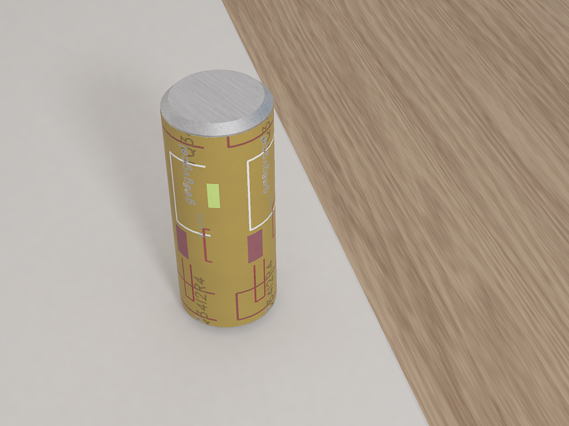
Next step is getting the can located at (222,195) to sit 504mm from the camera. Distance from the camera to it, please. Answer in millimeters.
458mm.
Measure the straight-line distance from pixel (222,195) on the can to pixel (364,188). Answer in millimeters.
1170mm.
